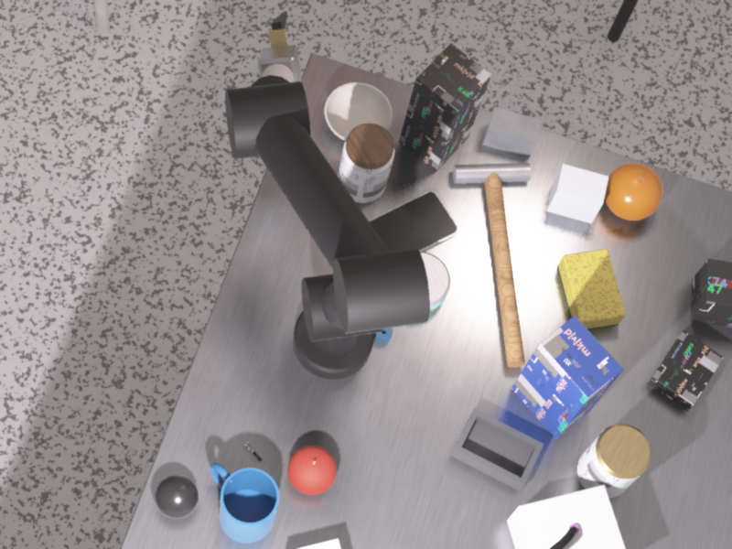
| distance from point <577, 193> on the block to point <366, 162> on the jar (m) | 0.3 |
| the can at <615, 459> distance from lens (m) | 2 |
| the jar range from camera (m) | 2.1 |
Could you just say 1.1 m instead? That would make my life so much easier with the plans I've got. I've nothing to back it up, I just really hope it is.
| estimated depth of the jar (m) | 2.1 |
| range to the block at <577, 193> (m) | 2.1 |
